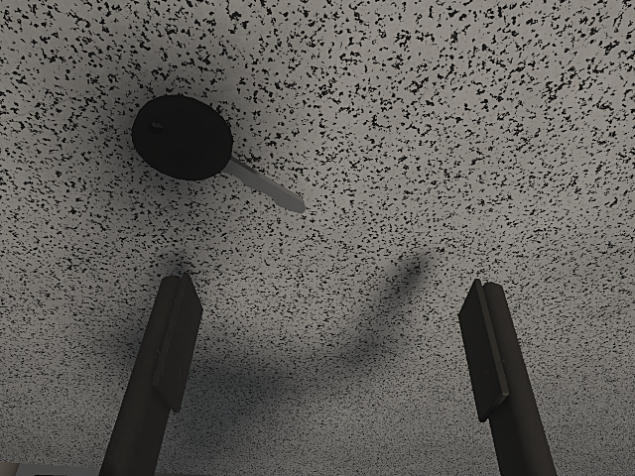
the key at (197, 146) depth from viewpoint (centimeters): 11.9
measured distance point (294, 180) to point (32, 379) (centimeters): 20.6
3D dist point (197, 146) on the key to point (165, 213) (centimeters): 3.4
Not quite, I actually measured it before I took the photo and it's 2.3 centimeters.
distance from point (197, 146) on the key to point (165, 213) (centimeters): 2.3
